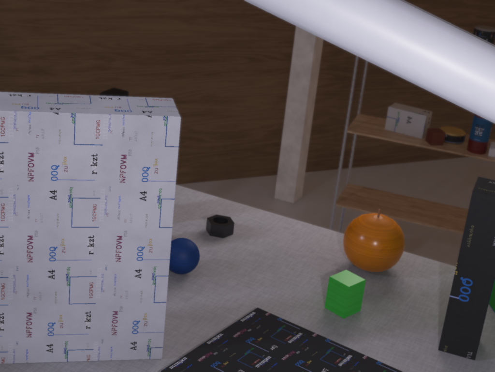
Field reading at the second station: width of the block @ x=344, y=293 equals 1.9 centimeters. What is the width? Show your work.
Real size: about 1.9 cm, as given
No estimate is needed, so the answer is 1.9 cm.
